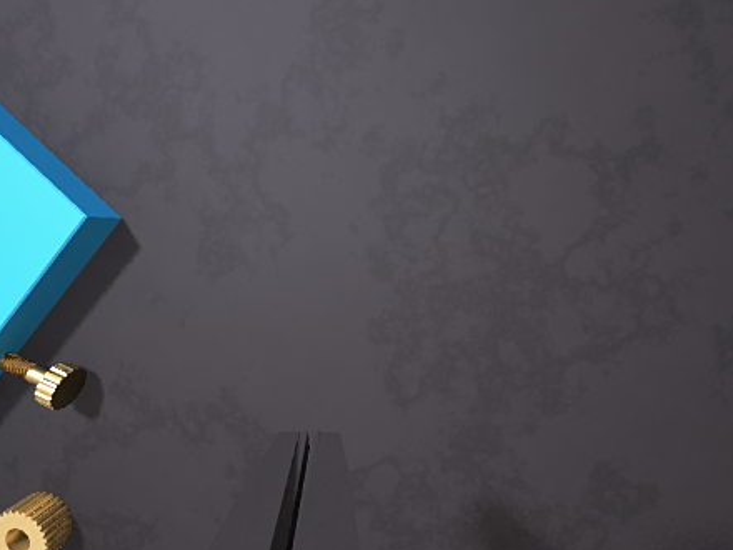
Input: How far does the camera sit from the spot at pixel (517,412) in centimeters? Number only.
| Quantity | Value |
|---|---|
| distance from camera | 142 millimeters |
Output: 14.2
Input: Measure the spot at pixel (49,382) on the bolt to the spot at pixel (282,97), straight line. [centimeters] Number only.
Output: 11.8
